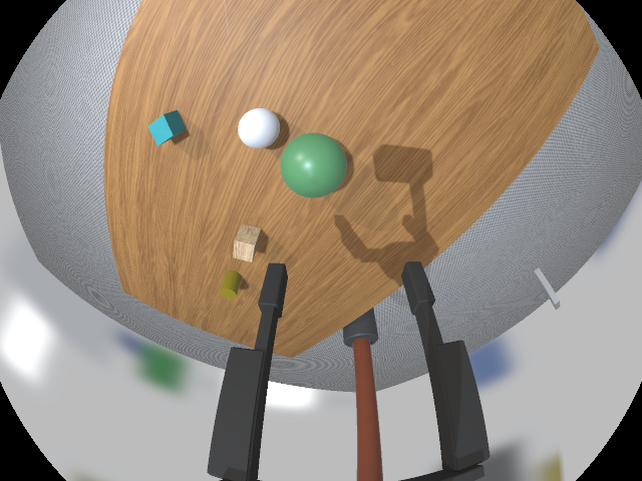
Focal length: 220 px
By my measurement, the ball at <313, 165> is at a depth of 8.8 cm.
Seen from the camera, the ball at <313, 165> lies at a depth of 8.8 cm.
